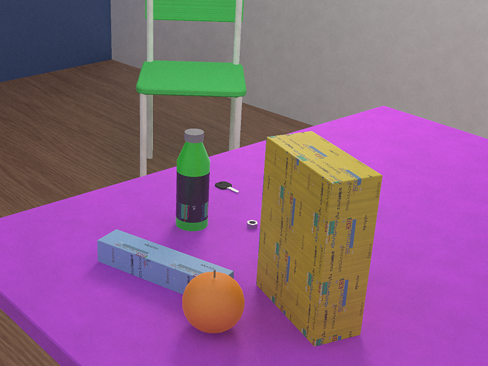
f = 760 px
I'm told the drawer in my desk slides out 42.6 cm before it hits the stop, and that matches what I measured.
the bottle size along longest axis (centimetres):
16.6
